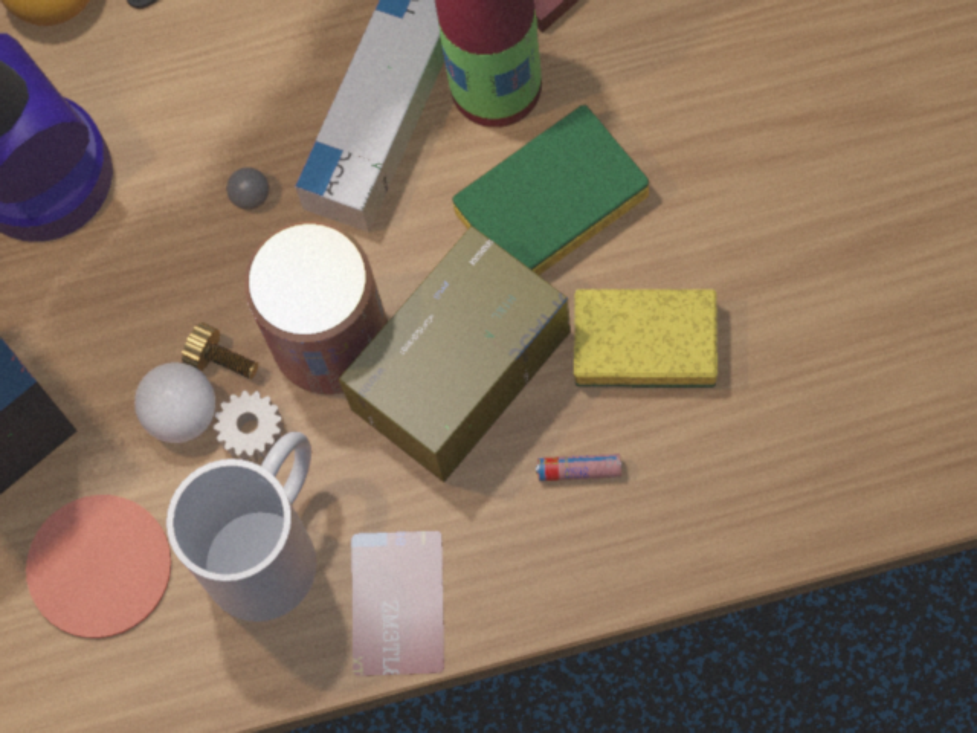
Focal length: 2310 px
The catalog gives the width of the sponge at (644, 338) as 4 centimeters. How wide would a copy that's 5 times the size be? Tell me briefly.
Going by the figure you gave, it's 20 centimeters.

